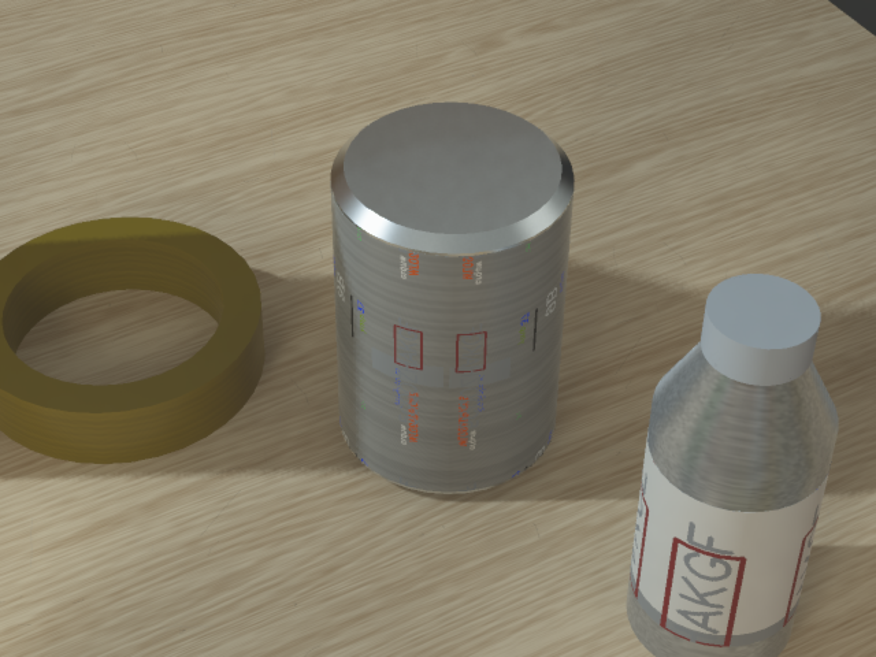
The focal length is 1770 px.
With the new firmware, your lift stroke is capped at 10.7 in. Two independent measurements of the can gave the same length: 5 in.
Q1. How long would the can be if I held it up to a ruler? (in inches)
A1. 5 in

